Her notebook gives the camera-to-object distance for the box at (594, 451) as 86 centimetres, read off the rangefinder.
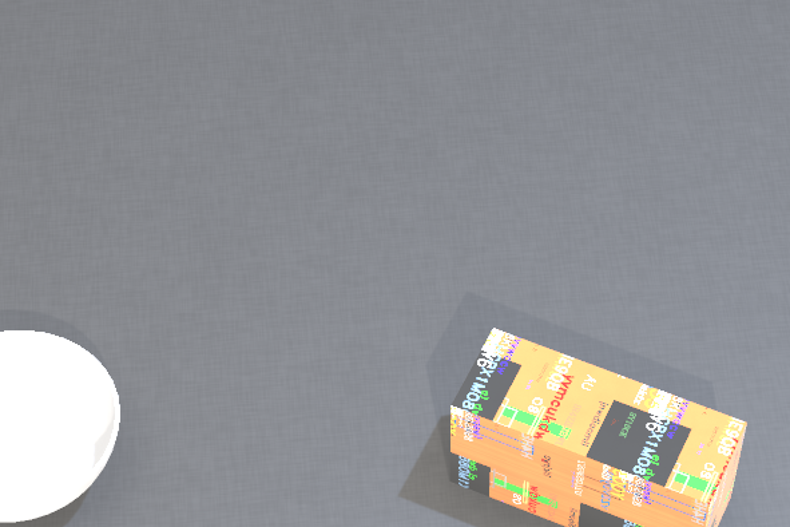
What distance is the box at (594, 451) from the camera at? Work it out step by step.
Depth = 86.0 cm (given)
So the depth is 86.0 cm.
